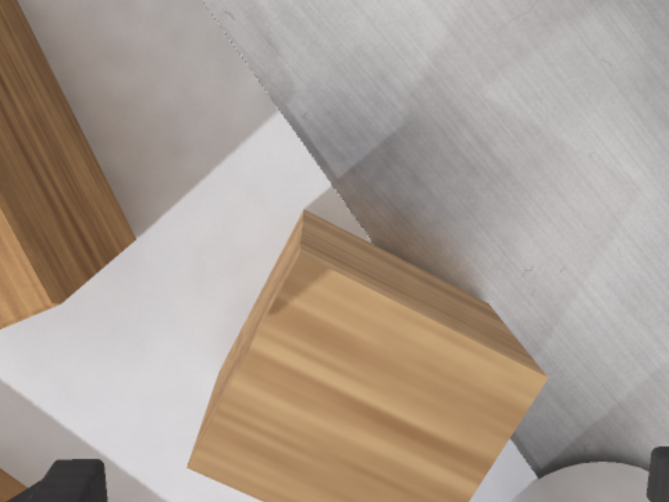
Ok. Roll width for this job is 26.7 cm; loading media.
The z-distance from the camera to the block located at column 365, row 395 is 13.1 cm.
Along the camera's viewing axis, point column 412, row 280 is 15.4 cm out.
